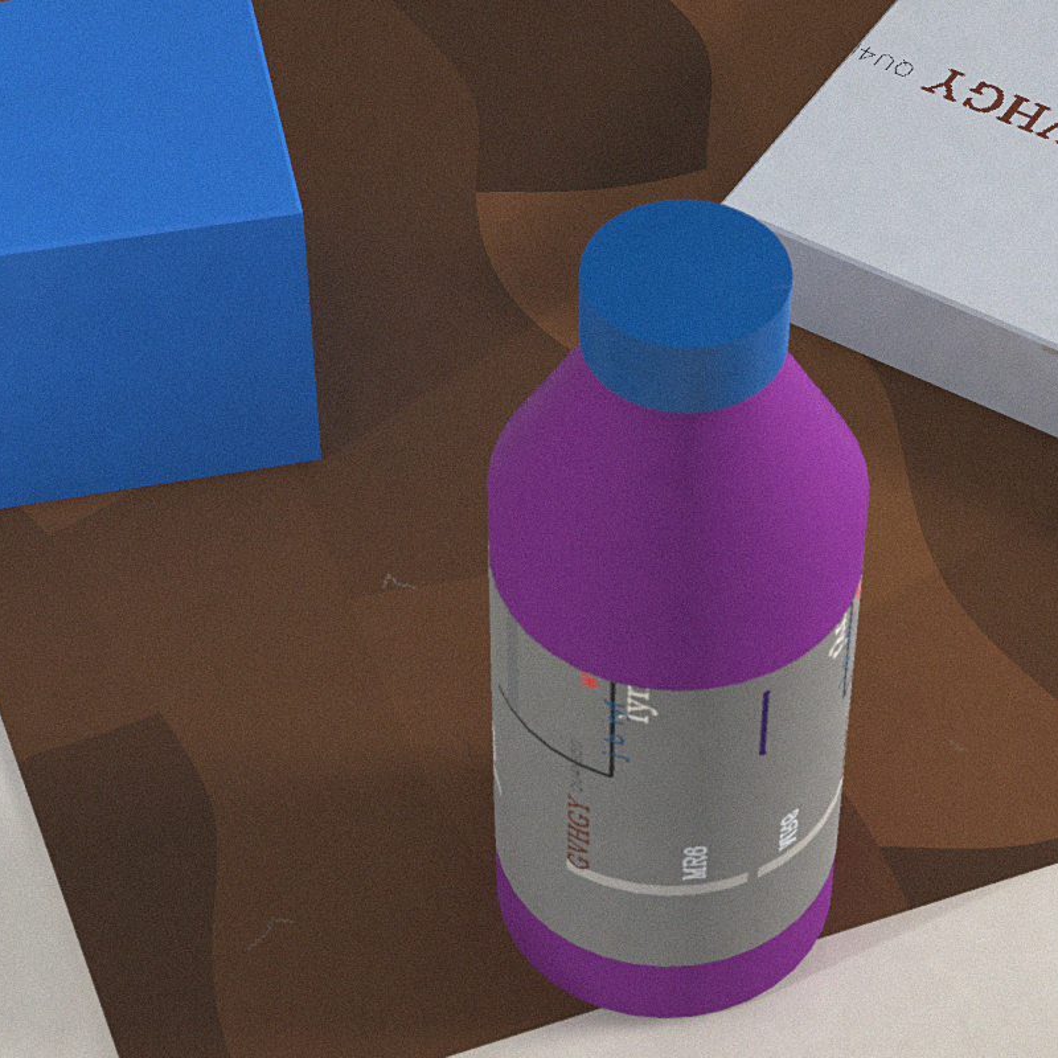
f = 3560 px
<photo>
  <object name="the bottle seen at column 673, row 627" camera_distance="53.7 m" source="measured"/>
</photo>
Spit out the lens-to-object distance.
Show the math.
53.7 m can't be right, so I'll go by the picture.
Physical span ~ 5.6 cm
Edges: (489, 611), (858, 606)
Span in pixels = sqrt((858 - 489)**2 + (611 - 606)**2) = 369 px
Depth = focal length * physical span / span in pixels = 3560 * 5.6 / 369 = 54.0 cm
